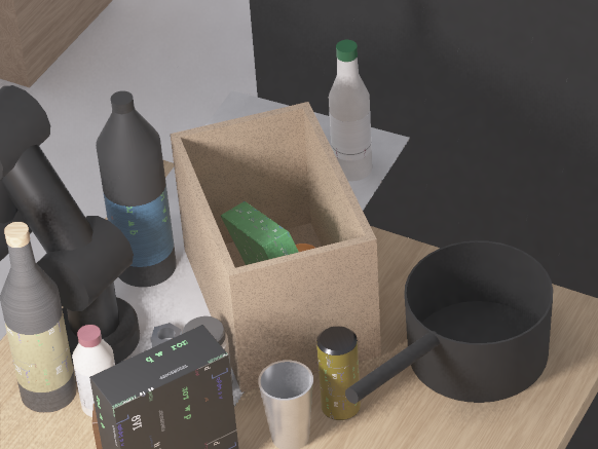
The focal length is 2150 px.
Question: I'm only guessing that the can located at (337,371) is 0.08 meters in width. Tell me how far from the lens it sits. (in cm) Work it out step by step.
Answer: Real size ≈ 5.1 cm
Opposite edges: (318, 374), (357, 371)
Apparent size = √((357 − 318)² + (374 − 371)²) = 39 px
Distance = focal length × real size ÷ apparent size = 2150 × 5.1 ÷ 39 = 281.2 cm
